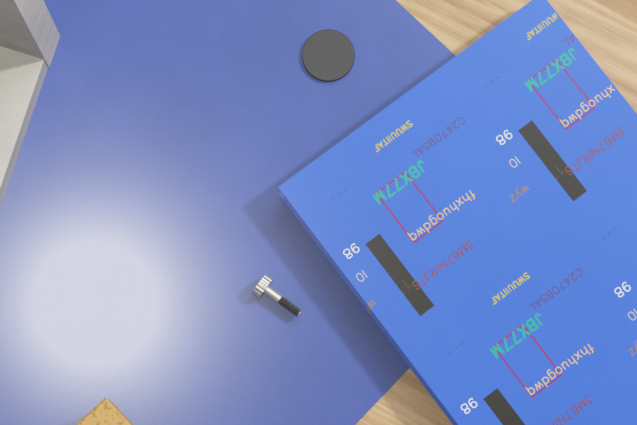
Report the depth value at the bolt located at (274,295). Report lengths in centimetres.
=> about 83.2 cm
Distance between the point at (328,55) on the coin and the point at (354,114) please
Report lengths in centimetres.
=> about 2.6 cm
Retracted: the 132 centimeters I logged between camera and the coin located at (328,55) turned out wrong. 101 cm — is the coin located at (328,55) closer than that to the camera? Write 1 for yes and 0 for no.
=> 1
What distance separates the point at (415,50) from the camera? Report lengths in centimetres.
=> about 85.5 cm
